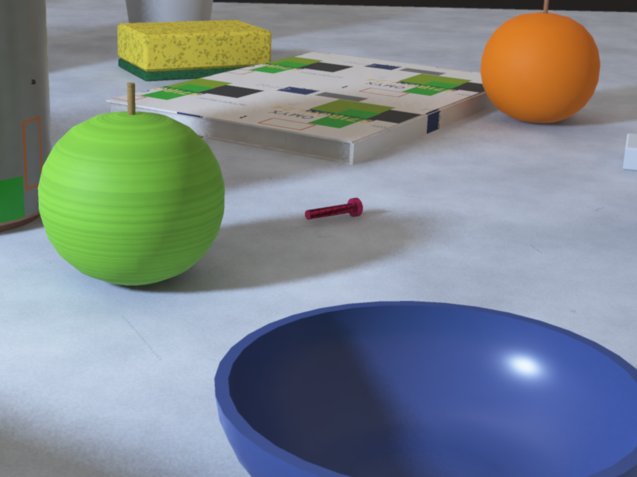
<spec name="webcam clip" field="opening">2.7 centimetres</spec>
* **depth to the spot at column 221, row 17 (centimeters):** 102.2
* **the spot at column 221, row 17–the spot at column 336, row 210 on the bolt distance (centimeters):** 61.7
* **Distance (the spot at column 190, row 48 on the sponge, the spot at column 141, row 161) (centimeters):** 39
